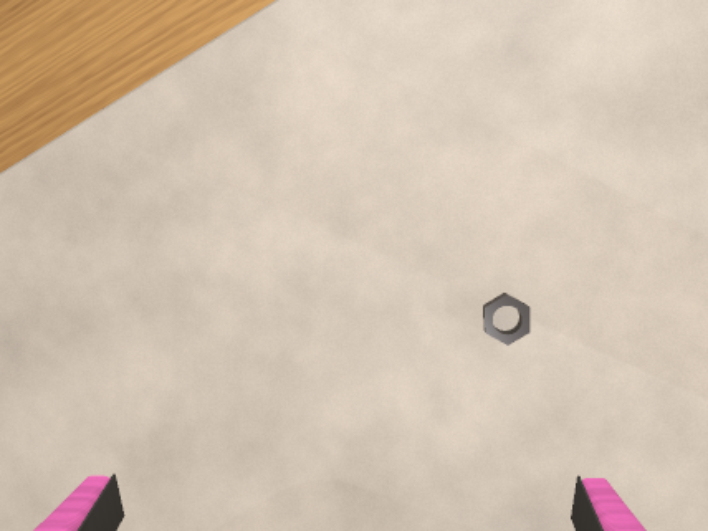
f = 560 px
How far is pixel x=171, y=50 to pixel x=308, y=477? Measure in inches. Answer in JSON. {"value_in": 44.6}
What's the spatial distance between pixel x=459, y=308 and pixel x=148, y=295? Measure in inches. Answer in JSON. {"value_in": 5.9}
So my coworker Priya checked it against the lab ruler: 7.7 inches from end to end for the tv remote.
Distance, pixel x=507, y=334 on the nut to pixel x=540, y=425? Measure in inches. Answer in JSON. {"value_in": 1.9}
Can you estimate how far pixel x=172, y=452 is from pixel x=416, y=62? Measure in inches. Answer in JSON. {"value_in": 8.6}
